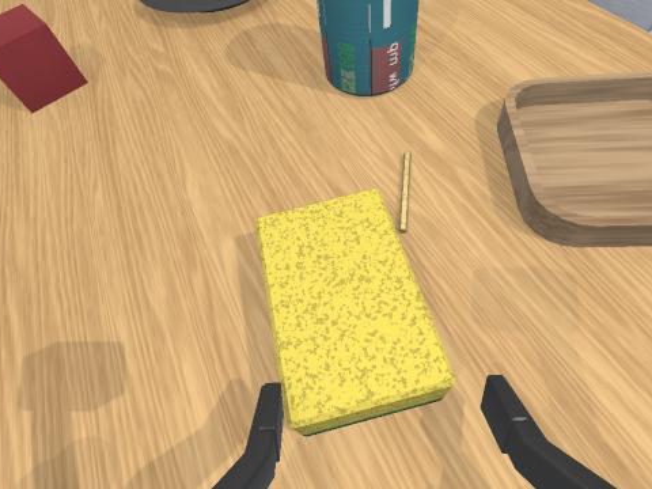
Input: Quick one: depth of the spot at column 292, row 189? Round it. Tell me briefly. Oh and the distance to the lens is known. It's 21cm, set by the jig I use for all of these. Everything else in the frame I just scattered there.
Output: From what you told me, 21cm.
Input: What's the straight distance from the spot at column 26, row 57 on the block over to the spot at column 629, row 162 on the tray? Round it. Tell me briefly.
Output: Straight line: 37cm.
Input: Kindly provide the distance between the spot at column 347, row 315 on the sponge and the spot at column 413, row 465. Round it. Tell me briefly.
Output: Straight line: 6cm.
